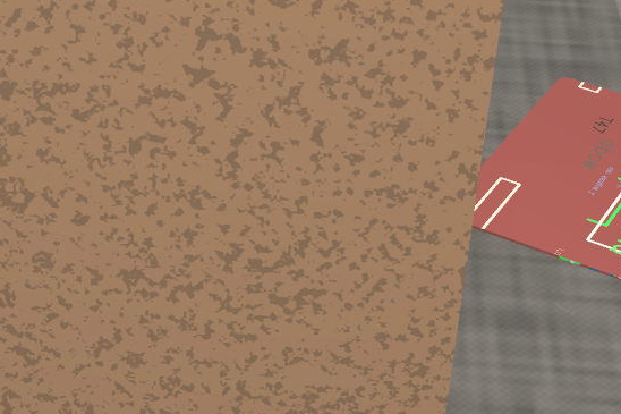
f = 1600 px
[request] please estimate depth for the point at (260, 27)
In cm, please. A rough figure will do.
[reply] 17 centimetres
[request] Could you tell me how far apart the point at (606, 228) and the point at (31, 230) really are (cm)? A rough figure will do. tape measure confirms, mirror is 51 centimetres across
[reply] 26 centimetres
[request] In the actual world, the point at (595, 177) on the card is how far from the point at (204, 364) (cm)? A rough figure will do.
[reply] 26 centimetres
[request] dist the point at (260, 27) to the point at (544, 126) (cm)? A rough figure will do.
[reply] 30 centimetres
